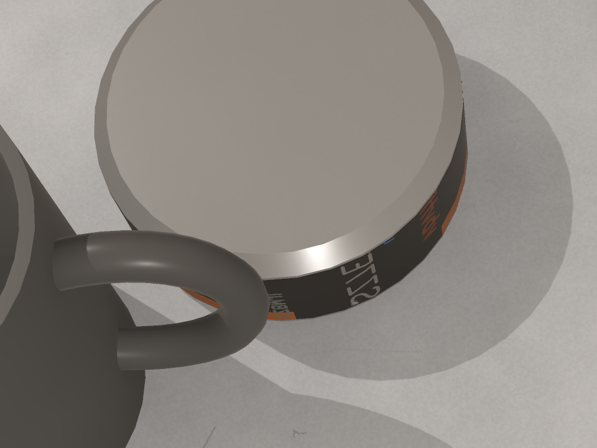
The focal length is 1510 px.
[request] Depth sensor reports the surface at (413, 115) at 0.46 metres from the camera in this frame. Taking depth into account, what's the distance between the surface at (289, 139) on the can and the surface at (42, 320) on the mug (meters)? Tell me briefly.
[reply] Straight line: 0.108 metres.
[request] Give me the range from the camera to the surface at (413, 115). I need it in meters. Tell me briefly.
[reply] Depth: 0.46 metres.
